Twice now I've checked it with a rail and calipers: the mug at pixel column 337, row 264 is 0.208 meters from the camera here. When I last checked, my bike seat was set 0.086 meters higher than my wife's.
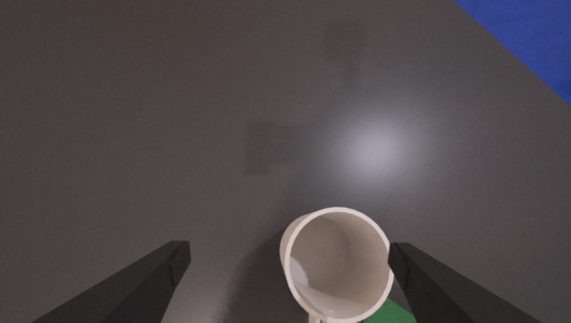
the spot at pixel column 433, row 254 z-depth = 0.217 meters
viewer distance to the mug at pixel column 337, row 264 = 0.208 meters
